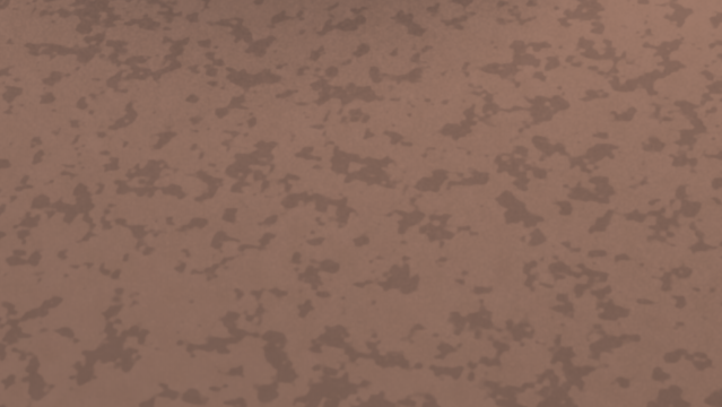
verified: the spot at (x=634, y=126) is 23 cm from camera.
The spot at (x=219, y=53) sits 25 cm from the camera.
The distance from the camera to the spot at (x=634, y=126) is 23 cm.
